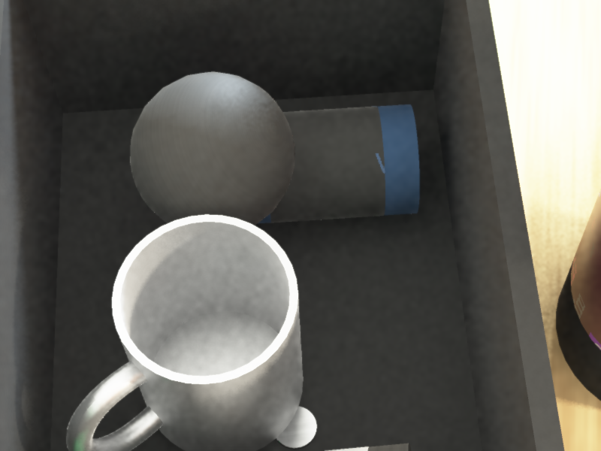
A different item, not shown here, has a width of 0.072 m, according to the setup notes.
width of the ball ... 0.065 m
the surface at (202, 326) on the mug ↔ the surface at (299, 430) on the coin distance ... 0.063 m
